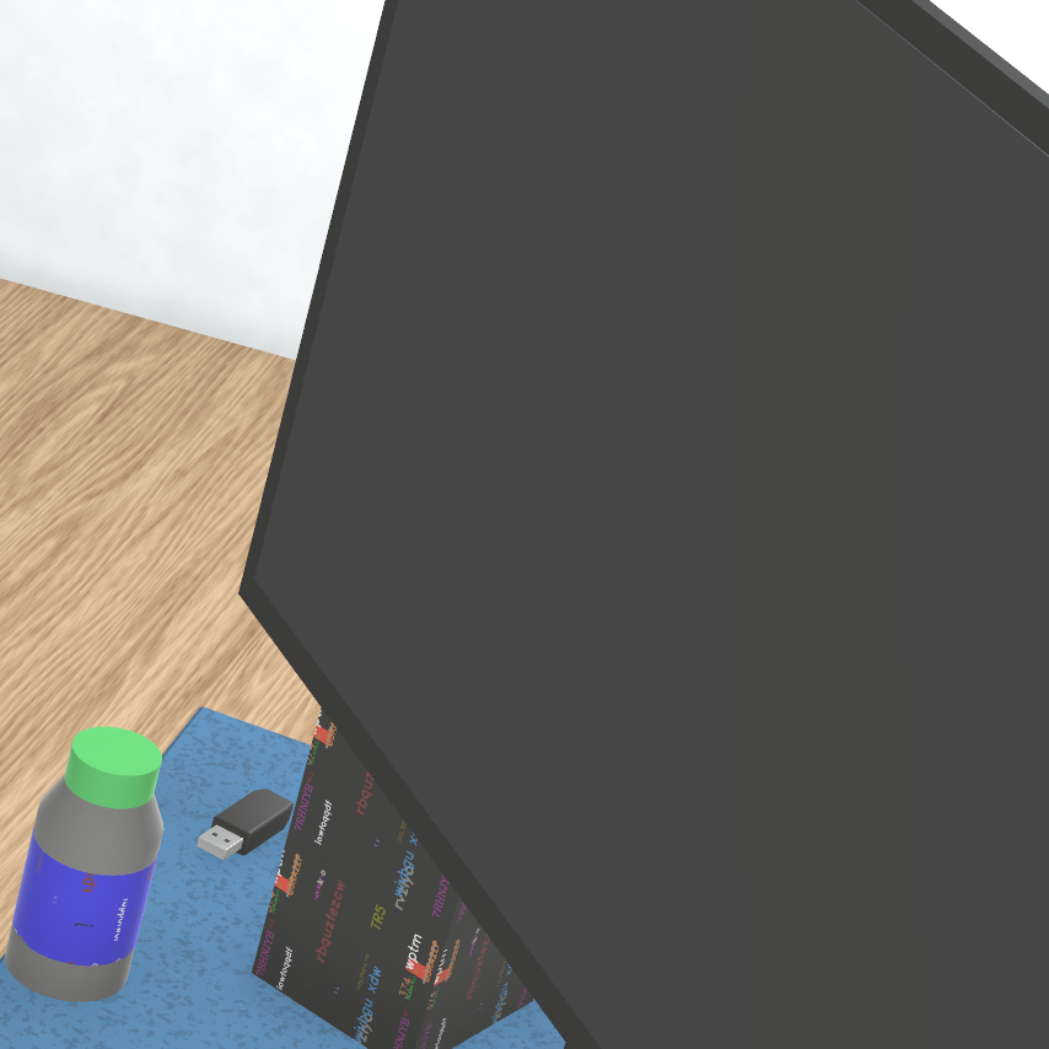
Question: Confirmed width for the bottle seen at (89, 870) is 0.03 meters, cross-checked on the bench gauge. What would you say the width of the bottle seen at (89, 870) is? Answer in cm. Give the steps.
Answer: Real size ~ 3.0 cm, as given
No estimate is needed, so the answer is 3.0 cm.
